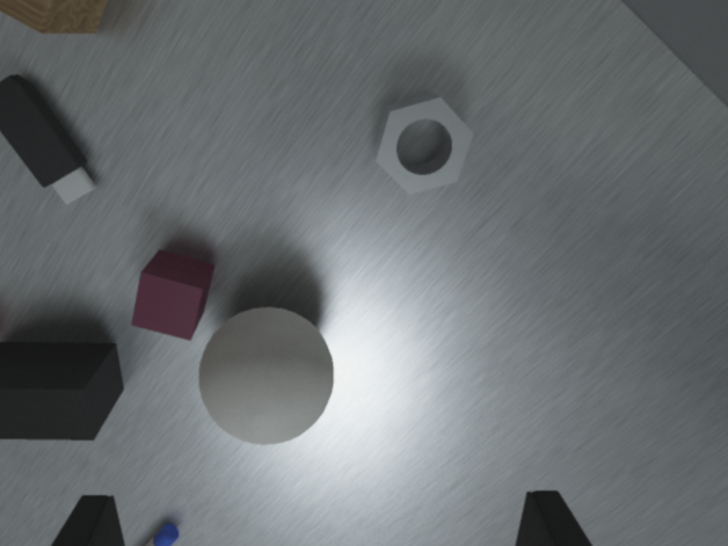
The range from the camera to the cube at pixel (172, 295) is 215 millimeters.
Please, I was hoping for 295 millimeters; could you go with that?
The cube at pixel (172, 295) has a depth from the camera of 215 millimeters.
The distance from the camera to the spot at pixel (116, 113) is 210 millimeters.
